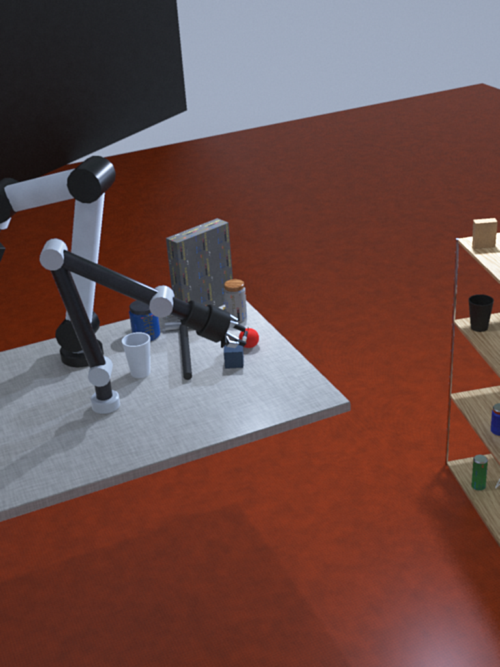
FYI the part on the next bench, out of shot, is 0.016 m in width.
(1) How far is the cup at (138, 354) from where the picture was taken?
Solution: 2.58 m
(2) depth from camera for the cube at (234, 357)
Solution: 2.63 m
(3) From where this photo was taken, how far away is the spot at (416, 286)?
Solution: 5.02 m
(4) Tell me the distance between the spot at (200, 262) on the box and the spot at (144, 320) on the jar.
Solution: 0.26 m
